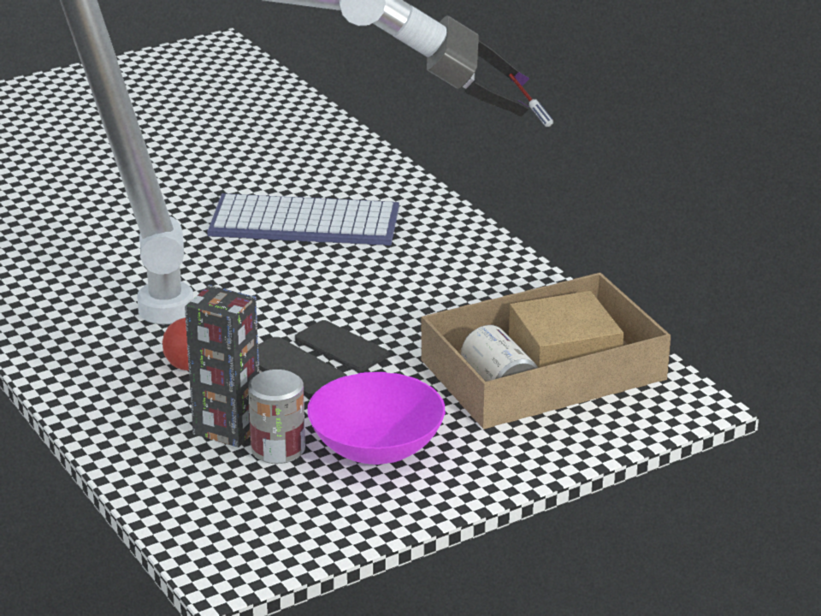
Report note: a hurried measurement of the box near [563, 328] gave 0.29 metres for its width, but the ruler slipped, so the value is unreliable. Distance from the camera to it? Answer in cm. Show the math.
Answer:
True size ≈ 15.4 cm
Opposite edges: (511, 338), (614, 320)
Apparent size = √((614 − 511)² + (338 − 320)²) = 105 px
Focal length ≈ 2000 px
Depth = focal length × true size ÷ apparent size = 2000 × 15.4 ÷ 105 = 293.3 cm
